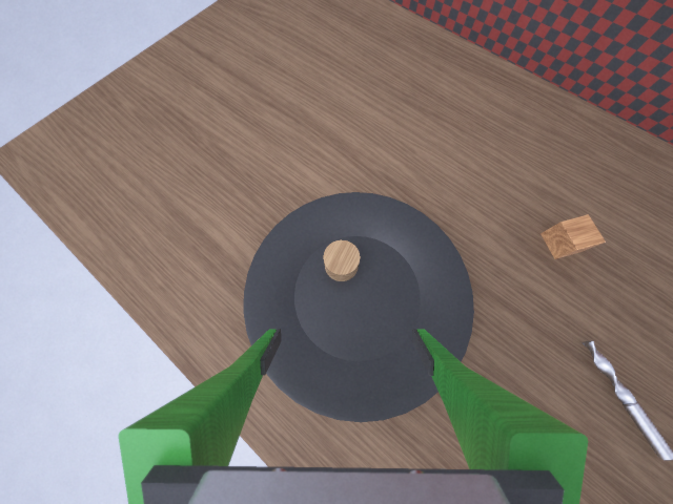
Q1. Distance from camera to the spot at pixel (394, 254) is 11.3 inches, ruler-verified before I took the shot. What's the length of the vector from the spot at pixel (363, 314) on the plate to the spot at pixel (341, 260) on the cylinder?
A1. about 2.2 inches

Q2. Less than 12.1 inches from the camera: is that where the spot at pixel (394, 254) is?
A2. yes

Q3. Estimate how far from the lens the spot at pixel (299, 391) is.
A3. about 9.4 inches

